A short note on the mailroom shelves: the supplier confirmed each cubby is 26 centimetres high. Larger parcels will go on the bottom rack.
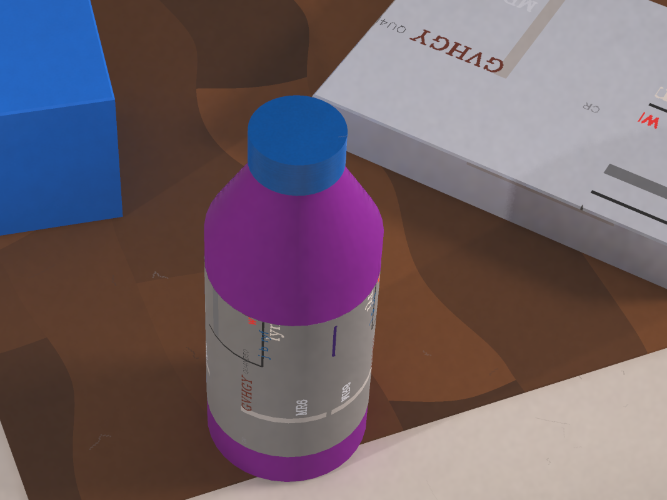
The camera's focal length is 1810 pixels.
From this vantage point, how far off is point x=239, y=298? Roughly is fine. approx. 56 centimetres
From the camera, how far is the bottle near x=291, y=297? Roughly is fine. approx. 56 centimetres
